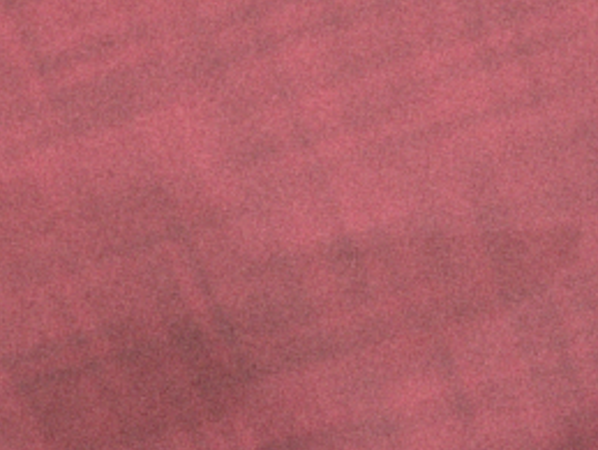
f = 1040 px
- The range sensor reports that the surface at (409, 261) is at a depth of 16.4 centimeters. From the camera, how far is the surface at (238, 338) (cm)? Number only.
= 17.2
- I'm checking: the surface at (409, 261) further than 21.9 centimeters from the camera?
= no
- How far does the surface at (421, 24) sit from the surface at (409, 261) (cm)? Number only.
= 3.9
